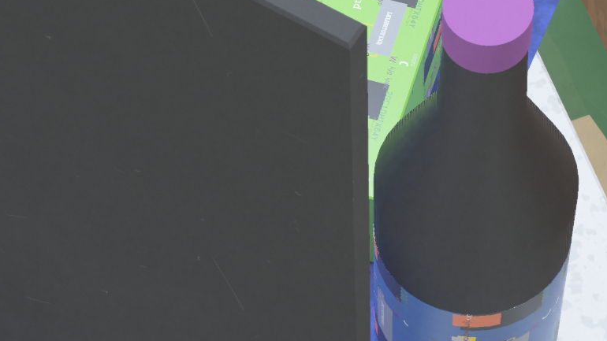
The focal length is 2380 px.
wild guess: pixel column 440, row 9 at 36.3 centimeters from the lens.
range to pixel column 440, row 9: 107.4 centimeters
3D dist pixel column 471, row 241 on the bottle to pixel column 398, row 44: 22.2 centimeters
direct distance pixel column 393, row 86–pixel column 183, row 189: 36.6 centimeters
